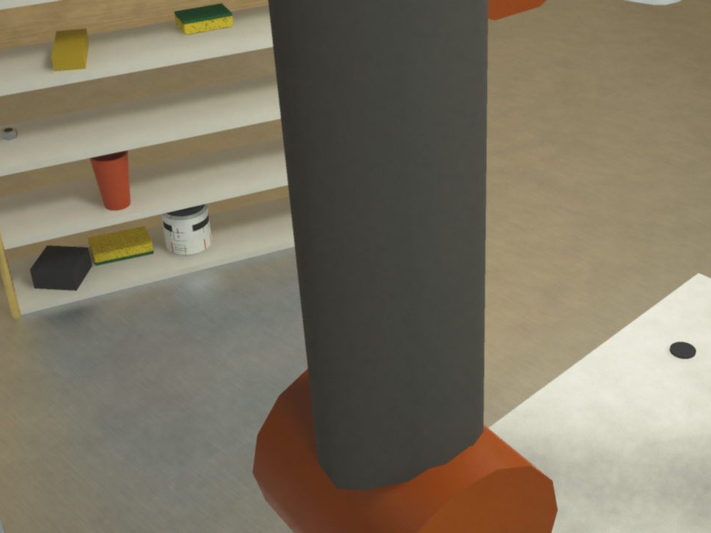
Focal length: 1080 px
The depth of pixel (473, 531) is 37.4 cm.
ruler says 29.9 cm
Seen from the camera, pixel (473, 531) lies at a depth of 29.9 cm.
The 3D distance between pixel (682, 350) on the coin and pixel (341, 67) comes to 43 cm.
